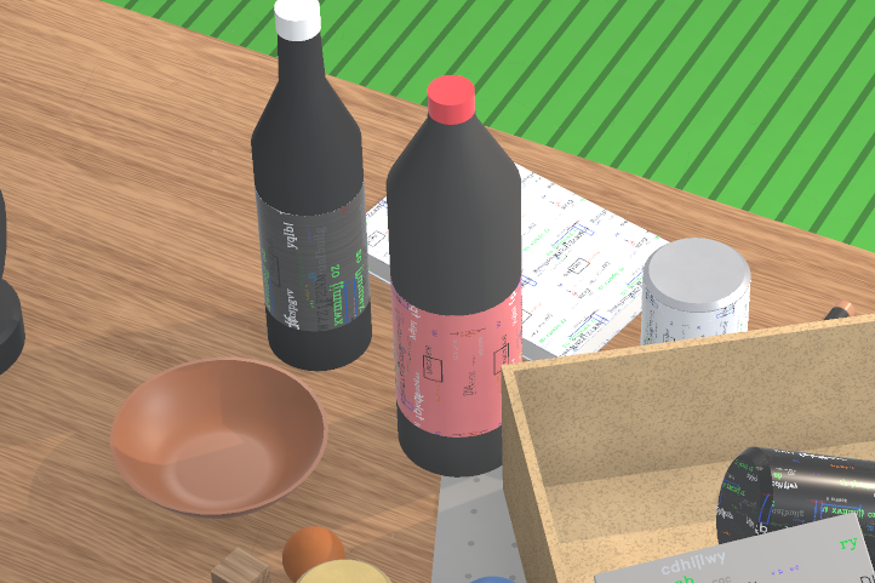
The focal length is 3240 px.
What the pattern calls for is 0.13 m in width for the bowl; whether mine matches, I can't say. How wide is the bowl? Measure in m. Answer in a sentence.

The width across the bowl works out to 0.15 m.

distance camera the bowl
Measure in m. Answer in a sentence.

The range from the camera to the bowl is 2.28 m.

